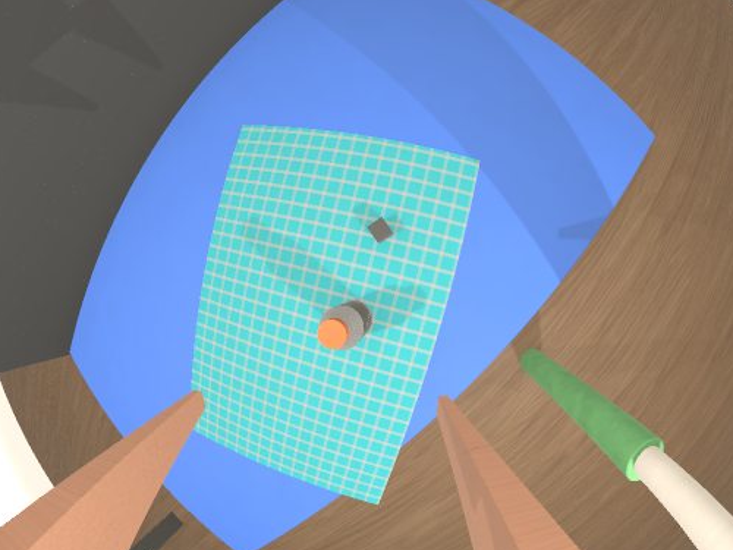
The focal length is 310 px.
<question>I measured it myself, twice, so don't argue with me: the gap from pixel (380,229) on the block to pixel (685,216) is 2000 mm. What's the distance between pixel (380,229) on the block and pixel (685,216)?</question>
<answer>Straight-line distance, pixel (380,229) on the block to pixel (685,216): 2000 mm.</answer>
